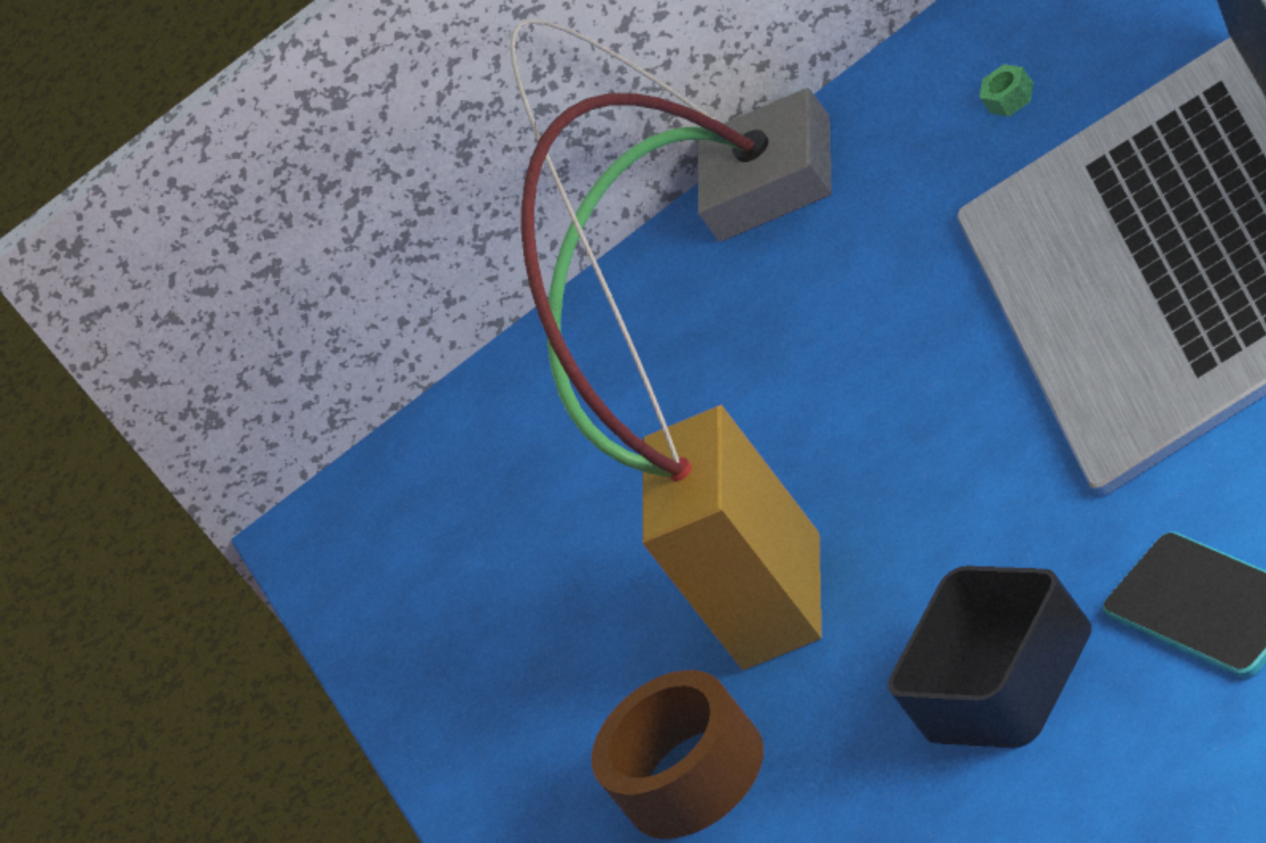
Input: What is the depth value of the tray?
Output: ~4.6 m.
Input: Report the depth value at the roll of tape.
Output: ~4.6 m.
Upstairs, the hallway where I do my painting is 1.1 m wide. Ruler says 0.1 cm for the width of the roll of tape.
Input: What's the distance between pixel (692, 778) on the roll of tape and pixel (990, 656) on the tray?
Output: ~0.21 m.
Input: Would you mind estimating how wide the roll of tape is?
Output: Roughly 0.1 m. The 0.1 cm figure must have the wrong number or unit.
